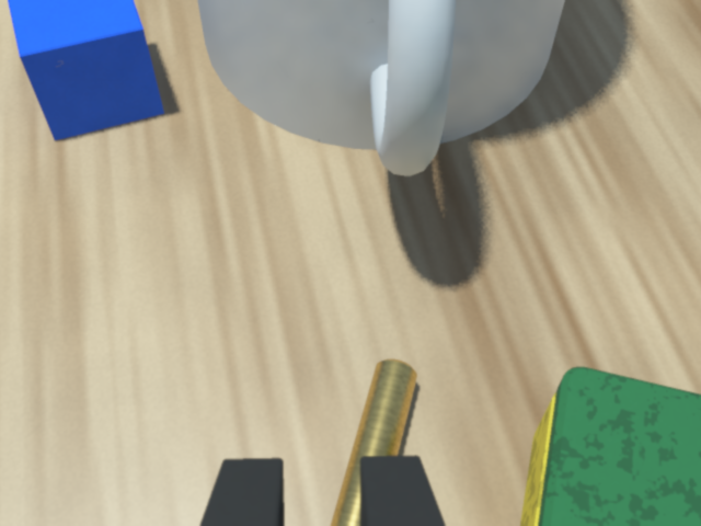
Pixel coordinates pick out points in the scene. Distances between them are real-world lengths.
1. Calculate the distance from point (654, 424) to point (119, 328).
Approx. 98 mm
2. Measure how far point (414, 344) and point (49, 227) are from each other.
Approx. 81 mm
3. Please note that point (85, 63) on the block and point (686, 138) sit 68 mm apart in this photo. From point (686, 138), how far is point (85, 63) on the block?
68 mm
